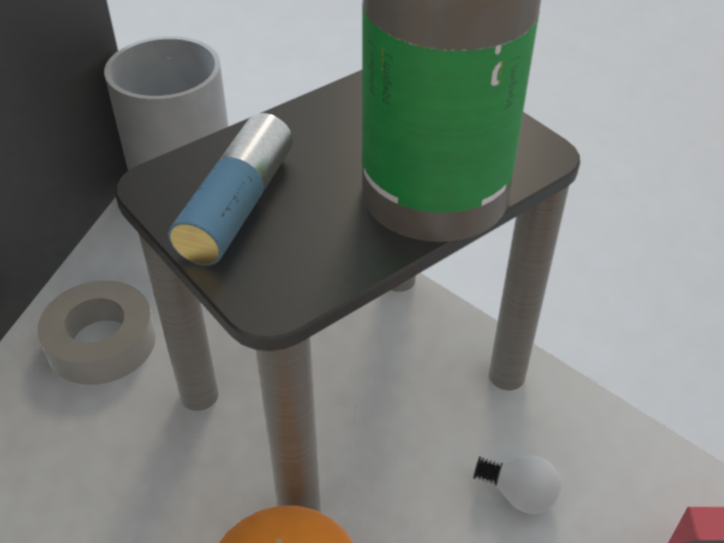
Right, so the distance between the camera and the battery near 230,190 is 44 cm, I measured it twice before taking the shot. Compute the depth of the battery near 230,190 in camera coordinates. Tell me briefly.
No need to estimate: it's 44 cm.
